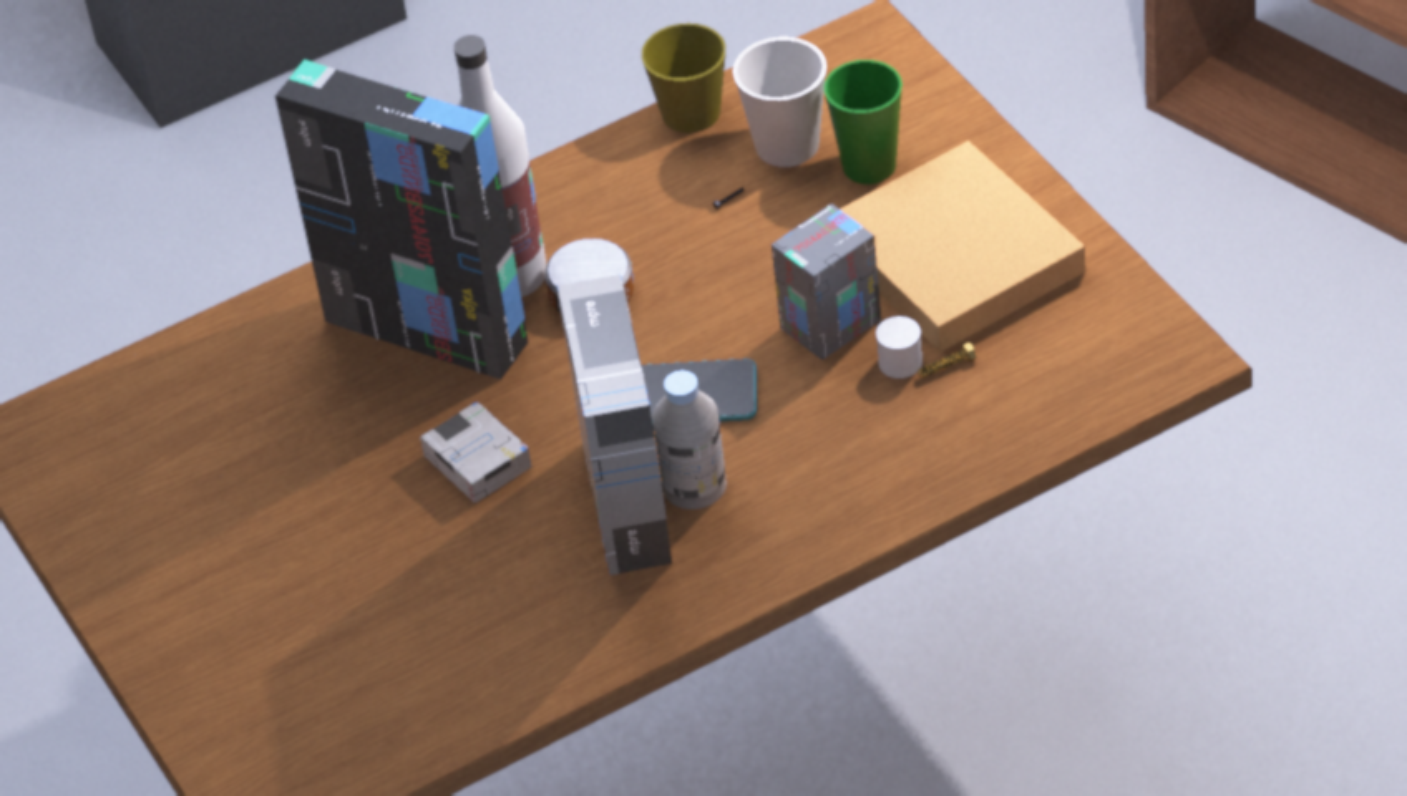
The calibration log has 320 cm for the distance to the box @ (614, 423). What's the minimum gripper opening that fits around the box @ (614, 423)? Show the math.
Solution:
Depth = 320.0 cm (as stated)
Edge pixels: (582, 430), (650, 418)
Apparent span = sqrt((650 - 582)^2 + (430 - 418)^2) = 69 px
Focal length: about 4070 px
Real span = depth * apparent span / focal length = 320.0 * 69 / 4070 = 5.4 cm
